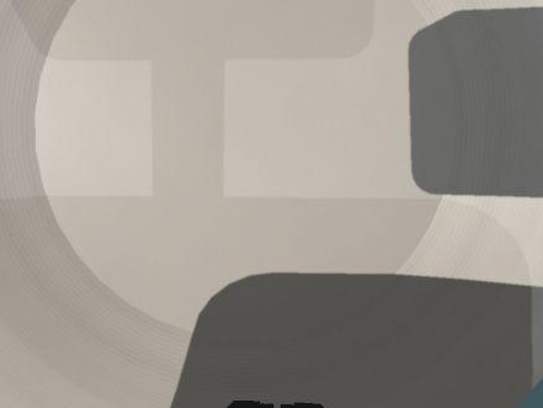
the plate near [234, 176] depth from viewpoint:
7.8 inches
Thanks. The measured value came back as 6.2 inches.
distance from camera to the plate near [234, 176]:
6.2 inches
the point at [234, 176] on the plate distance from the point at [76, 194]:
1.3 inches
